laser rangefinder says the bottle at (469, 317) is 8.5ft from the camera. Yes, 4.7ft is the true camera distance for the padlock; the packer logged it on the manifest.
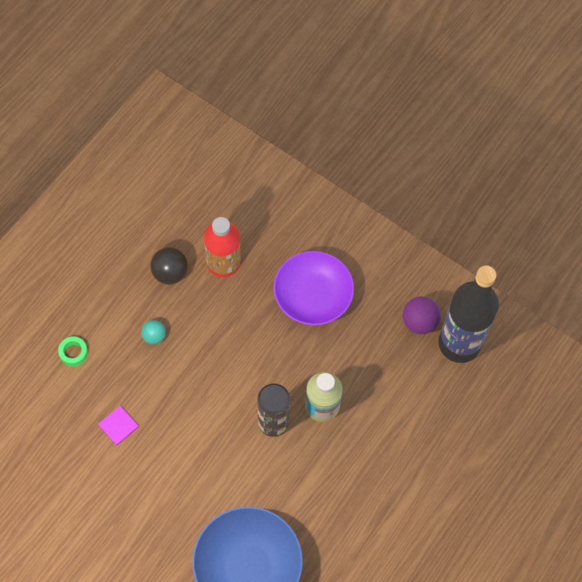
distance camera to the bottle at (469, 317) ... 8.5ft.
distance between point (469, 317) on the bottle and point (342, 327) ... 1.1ft.
